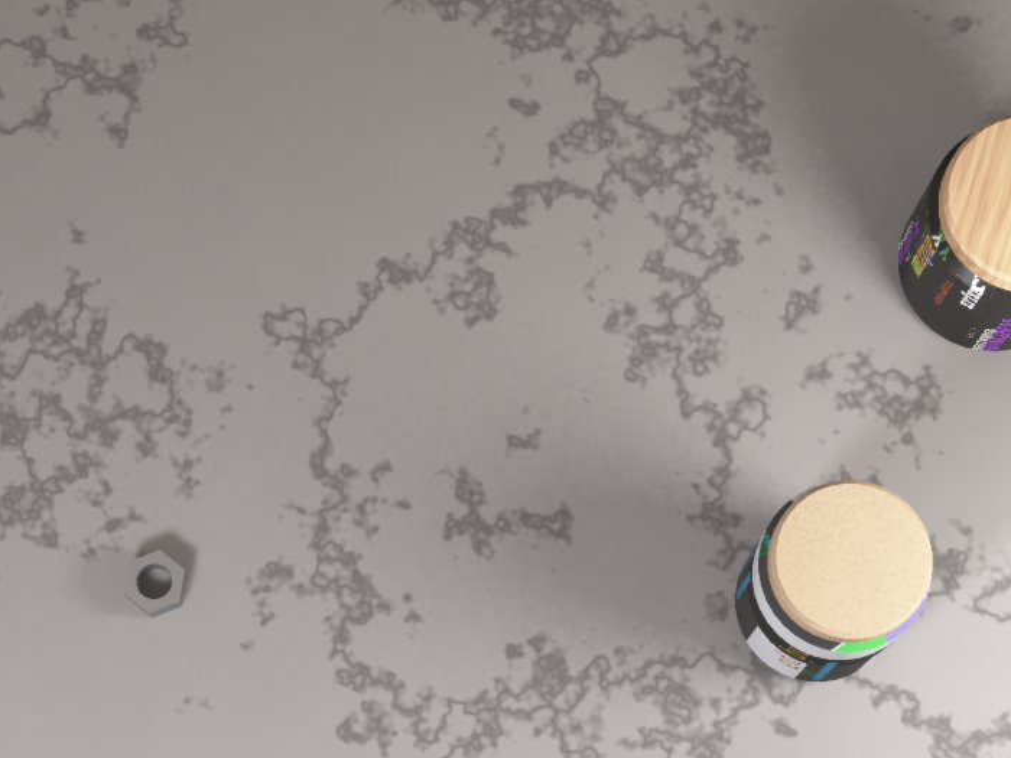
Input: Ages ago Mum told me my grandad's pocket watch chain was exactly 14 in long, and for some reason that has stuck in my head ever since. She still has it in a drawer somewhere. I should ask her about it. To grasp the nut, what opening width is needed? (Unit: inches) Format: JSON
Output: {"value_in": 1.2}
